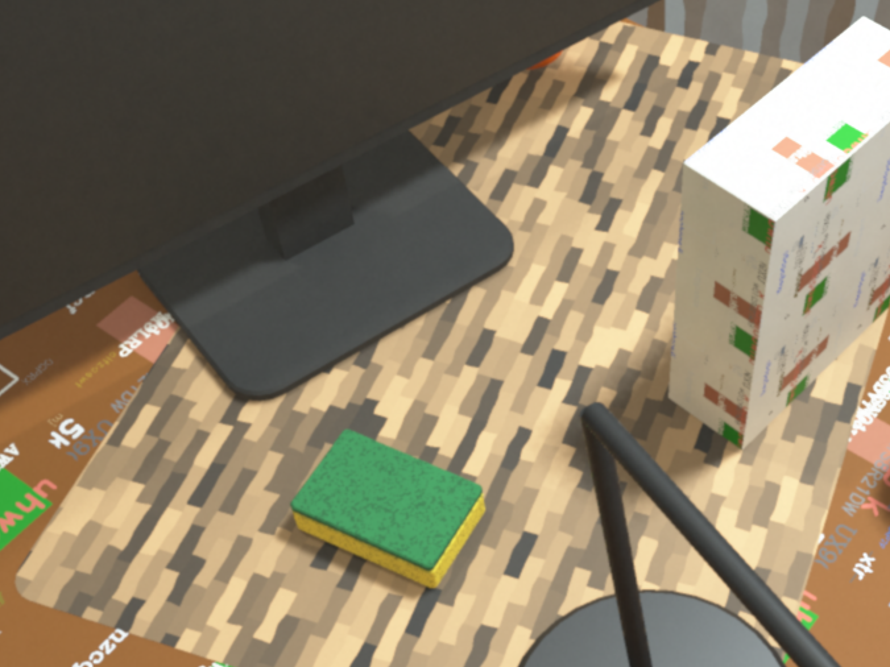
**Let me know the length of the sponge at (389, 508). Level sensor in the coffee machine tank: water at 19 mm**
100 mm

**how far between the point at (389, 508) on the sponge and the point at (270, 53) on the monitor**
272 mm

